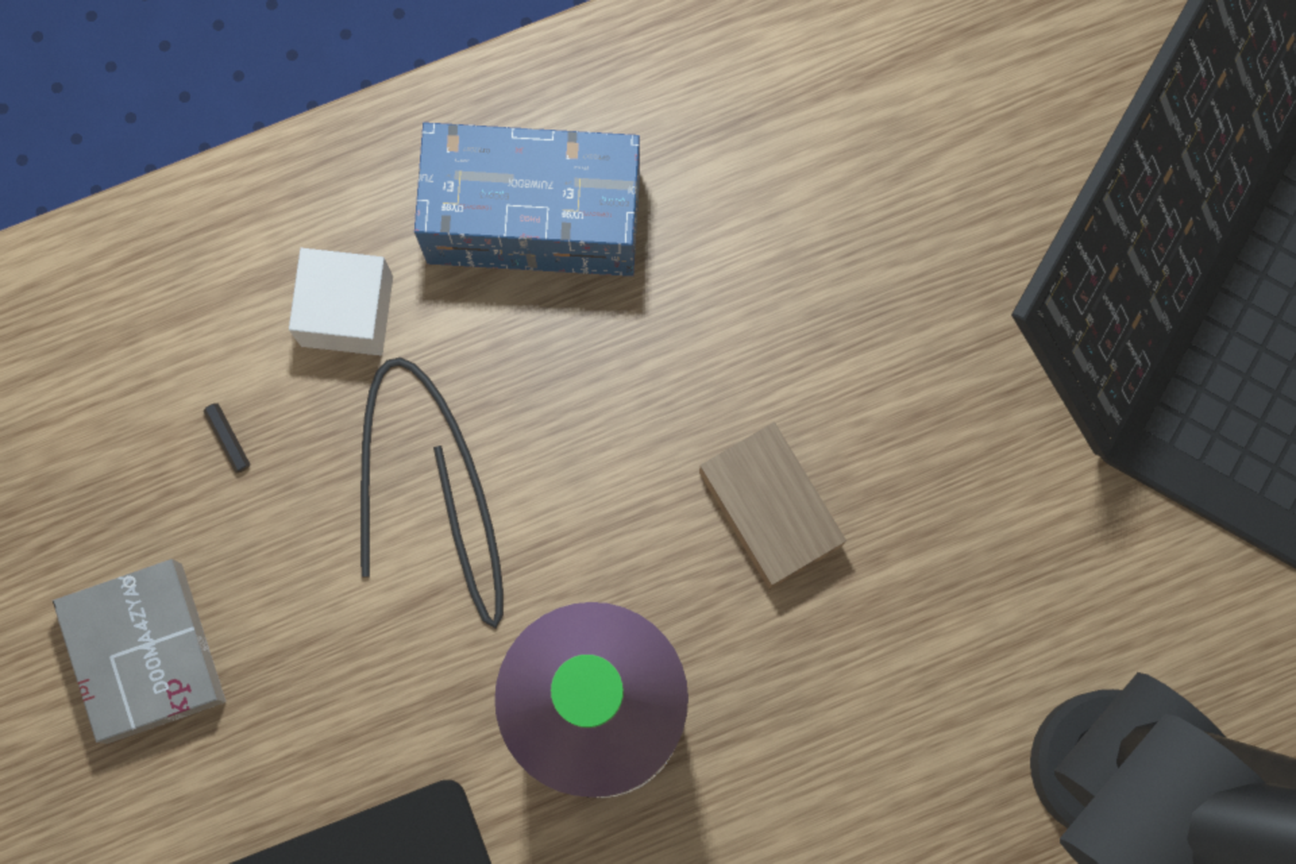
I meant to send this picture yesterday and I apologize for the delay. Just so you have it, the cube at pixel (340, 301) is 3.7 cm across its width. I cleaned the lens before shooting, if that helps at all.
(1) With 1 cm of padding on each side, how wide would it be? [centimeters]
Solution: 5.7
